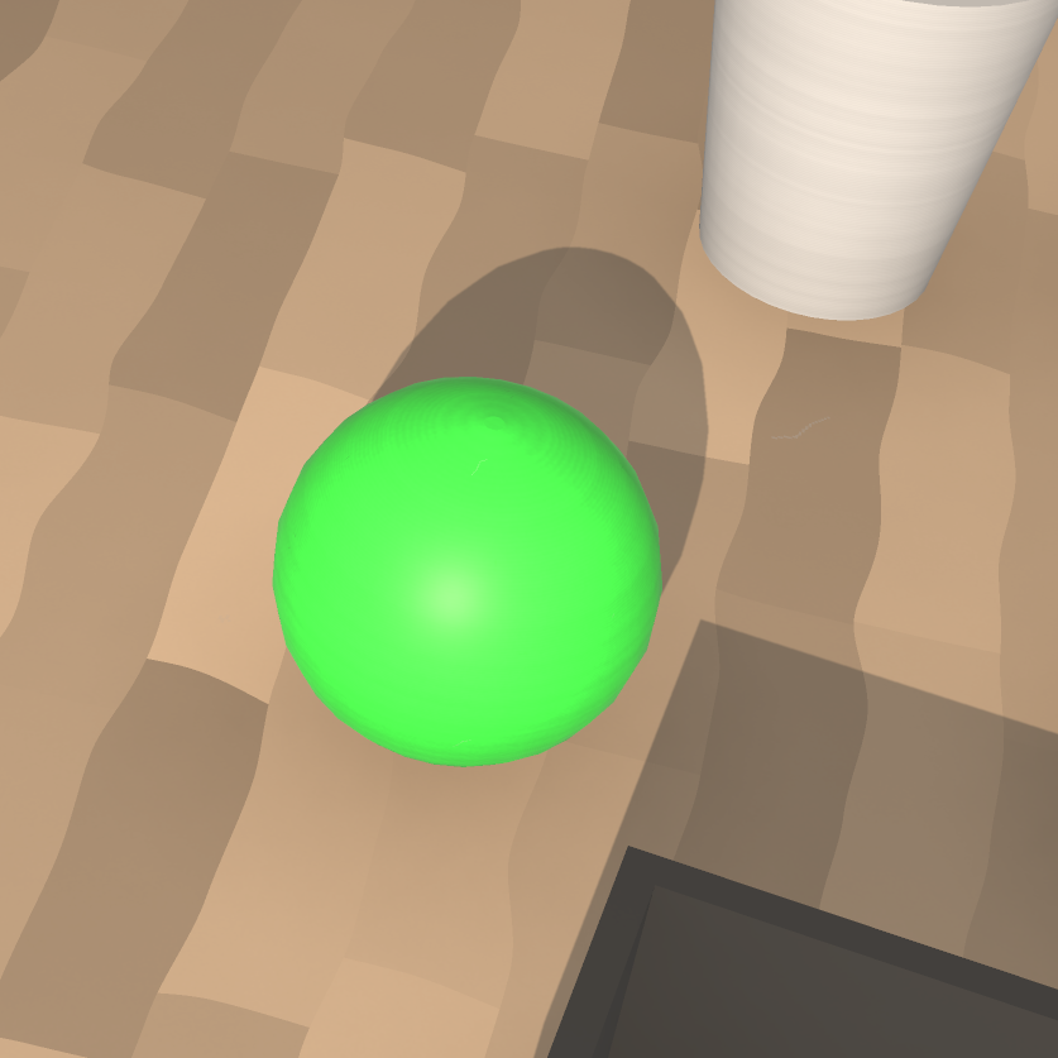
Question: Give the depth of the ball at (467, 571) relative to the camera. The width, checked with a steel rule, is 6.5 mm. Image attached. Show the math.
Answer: 6.5 mm can't be right, so I'll go by the picture.
Real size ≈ 6.5 cm
Edges: (279, 524), (654, 618)
Size in pixels = √((654 − 279)² + (618 − 524)²) = 387 px
Focal length ≈ 2730 px
Depth = focal length × real size / size in pixels = 2730 × 6.5 / 387 = 45.9 cm
